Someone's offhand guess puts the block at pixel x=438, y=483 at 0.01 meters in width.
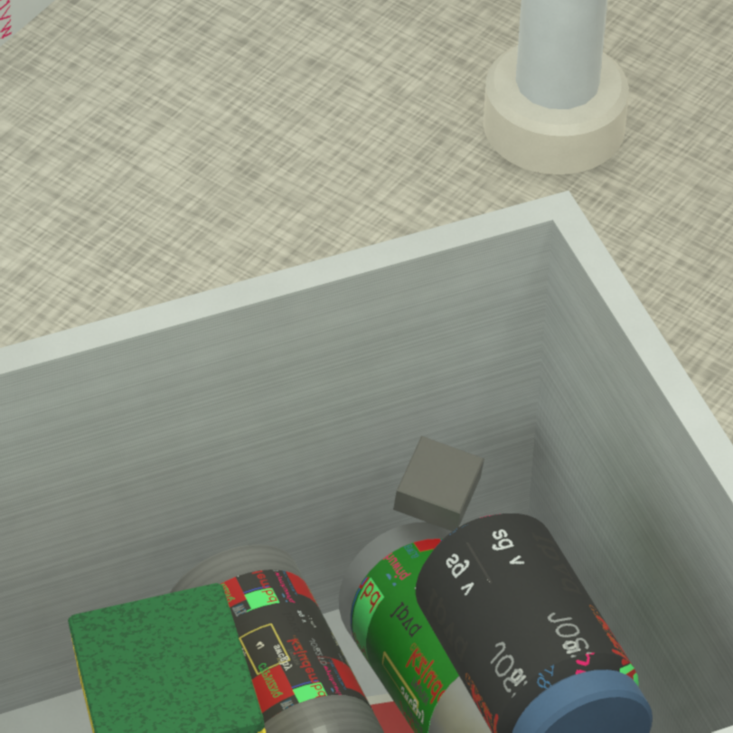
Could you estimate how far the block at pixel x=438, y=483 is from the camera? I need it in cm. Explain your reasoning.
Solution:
Physical size ≈ 3.1 cm
Endpoints: (405, 471), (472, 496)
Apparent size = √((472 - 405)² + (496 - 471)²) = 72 px
Focal length ≈ 3830 px
Depth = focal length · physical size / apparent size = 3830 · 3.1 / 72 = 164.9 cm
